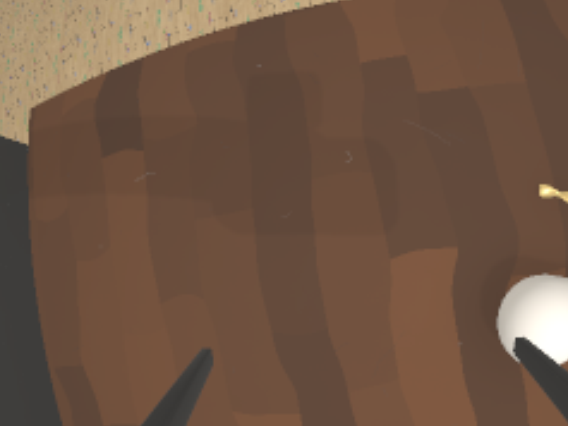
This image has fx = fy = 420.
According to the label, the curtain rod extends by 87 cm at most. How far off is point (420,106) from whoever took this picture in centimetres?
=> Estimated at 28 cm.
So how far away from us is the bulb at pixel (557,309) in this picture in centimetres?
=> Estimated at 19 cm.
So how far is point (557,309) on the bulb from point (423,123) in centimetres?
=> About 15.5 cm, straight-line.
